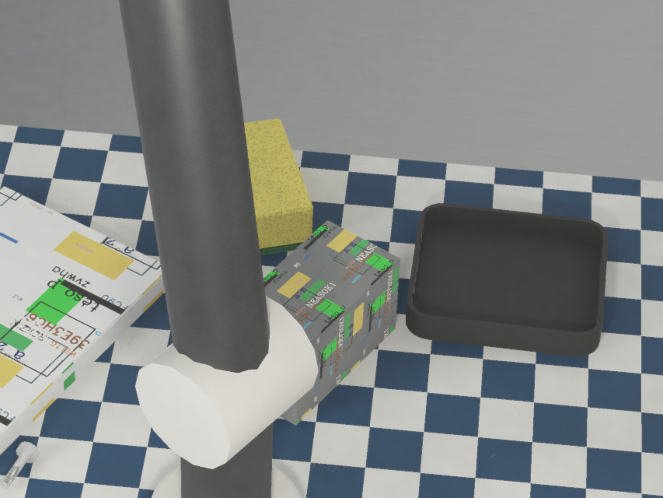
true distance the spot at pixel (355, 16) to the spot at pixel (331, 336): 1.9m
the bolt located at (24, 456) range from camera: 1.57m
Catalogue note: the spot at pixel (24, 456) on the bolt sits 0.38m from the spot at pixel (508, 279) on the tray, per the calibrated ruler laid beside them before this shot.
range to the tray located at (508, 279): 1.73m
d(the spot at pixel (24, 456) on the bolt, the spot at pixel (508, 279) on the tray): 0.38m
